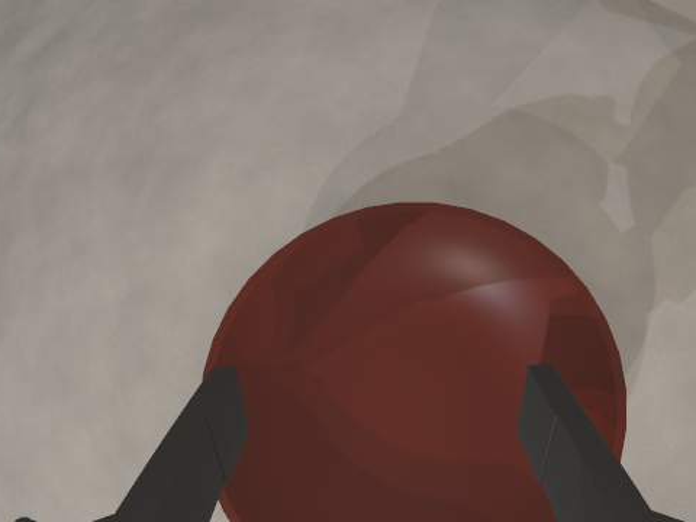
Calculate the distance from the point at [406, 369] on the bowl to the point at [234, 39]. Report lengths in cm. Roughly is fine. 18
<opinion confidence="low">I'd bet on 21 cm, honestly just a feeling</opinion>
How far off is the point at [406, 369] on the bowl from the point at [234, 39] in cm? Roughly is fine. 18
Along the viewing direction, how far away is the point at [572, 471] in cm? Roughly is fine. 7
